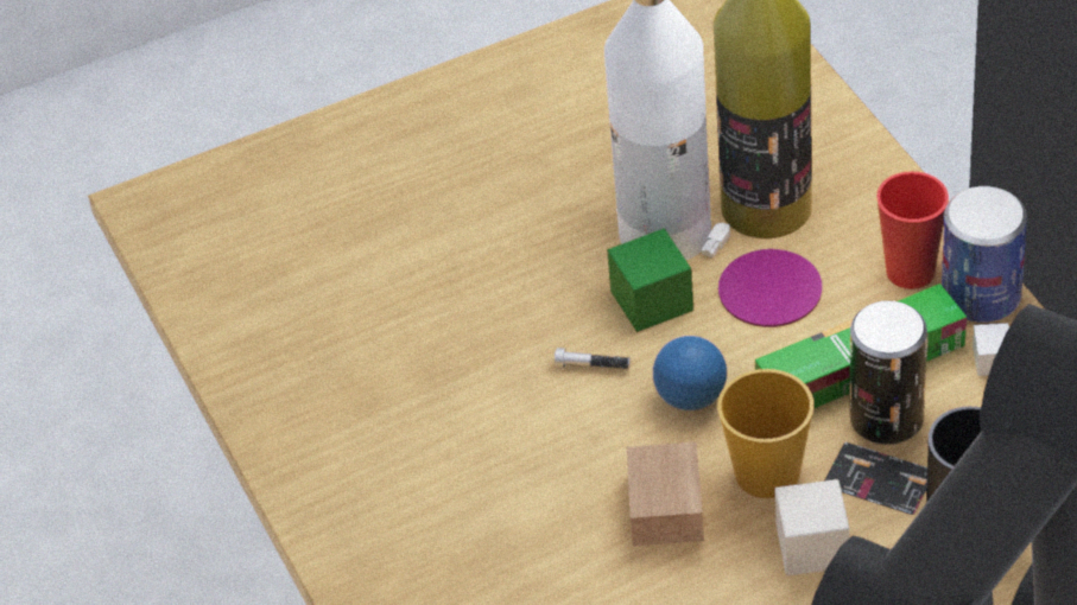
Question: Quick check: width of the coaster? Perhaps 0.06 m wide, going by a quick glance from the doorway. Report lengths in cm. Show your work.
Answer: Depth ≈ 250.2 cm
Endpoints: (718, 288), (822, 288)
Size in pixels = 822 − 718 = 104 px
Focal length ≈ 2700 px
Physical size = depth × size in pixels ÷ focal length = 250.2 × 104 ÷ 2700 = 9.6 cm
